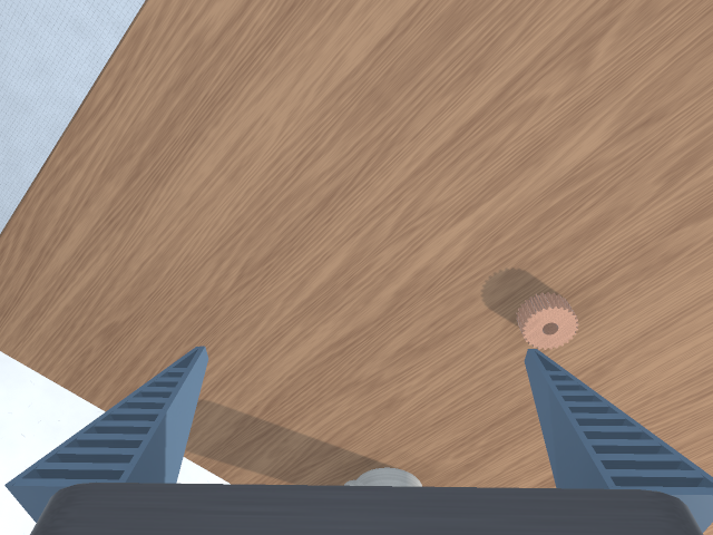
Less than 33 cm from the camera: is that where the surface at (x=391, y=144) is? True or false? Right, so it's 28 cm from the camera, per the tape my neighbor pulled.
True

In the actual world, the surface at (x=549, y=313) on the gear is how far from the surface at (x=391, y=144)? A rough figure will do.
16 cm

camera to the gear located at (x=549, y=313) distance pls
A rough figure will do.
That's 32 cm.

